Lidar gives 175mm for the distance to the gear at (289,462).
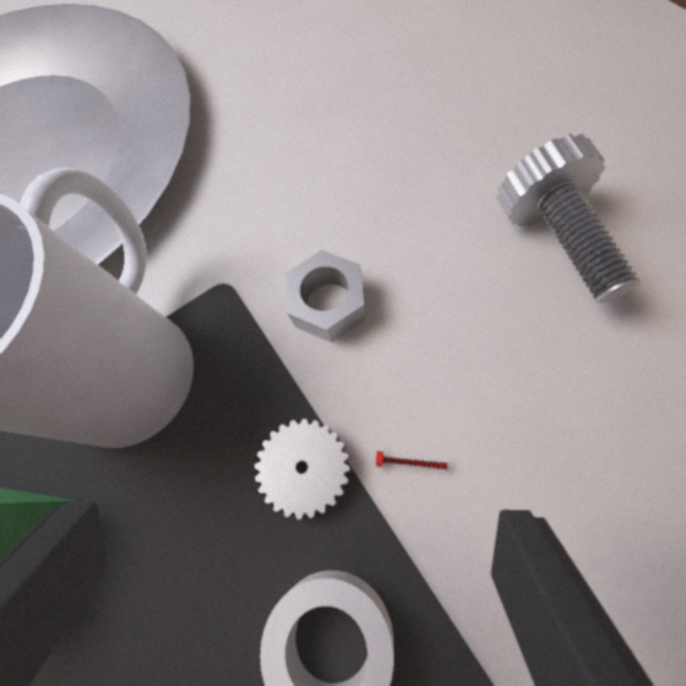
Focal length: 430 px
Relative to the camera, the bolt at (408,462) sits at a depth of 177mm.
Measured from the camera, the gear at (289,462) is 175mm away.
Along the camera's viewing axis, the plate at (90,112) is 267mm out.
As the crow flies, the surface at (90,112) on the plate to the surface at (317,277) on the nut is 194mm.
